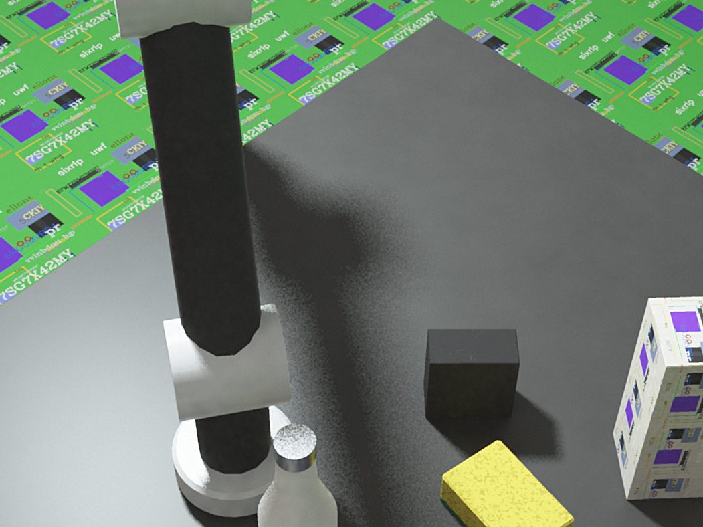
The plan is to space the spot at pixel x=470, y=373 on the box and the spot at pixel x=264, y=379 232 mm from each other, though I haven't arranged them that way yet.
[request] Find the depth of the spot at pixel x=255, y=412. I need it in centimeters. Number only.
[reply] 112.2
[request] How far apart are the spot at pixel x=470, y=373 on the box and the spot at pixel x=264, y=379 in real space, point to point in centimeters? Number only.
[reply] 21.8
